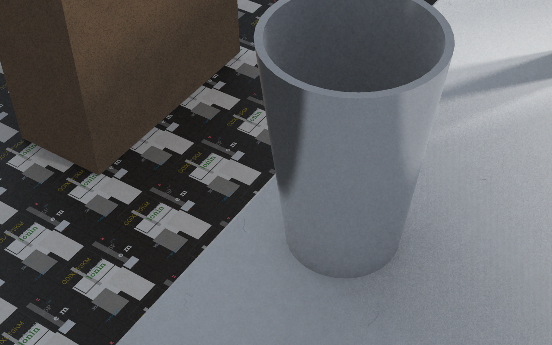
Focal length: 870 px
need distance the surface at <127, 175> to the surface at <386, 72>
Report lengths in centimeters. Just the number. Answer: 145.3
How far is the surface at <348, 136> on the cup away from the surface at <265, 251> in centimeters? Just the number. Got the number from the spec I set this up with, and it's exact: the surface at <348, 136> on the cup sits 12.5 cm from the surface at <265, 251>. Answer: 12.5
